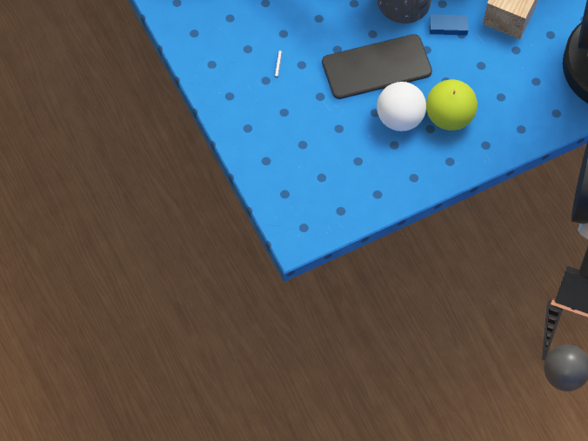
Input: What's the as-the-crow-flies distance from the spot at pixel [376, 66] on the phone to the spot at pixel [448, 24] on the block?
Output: It comes to 0.12 m.
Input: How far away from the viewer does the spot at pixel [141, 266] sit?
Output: Somewhere near 3.42 m.
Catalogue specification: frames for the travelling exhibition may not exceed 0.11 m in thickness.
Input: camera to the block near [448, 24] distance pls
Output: It's about 2.88 m away.
